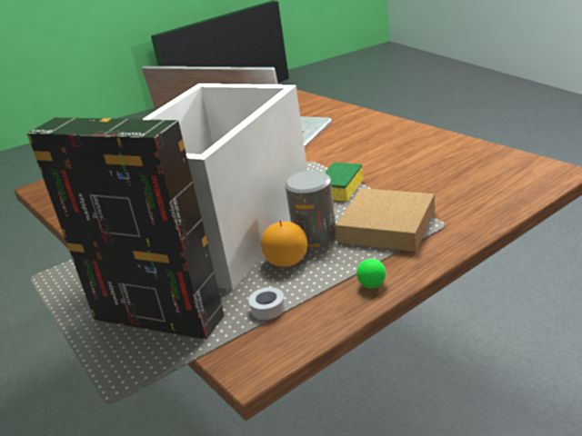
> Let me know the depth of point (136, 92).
399 centimetres.
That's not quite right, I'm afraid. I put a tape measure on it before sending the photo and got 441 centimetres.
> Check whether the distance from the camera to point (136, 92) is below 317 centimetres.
No.
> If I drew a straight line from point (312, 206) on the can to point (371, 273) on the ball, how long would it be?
17 centimetres.
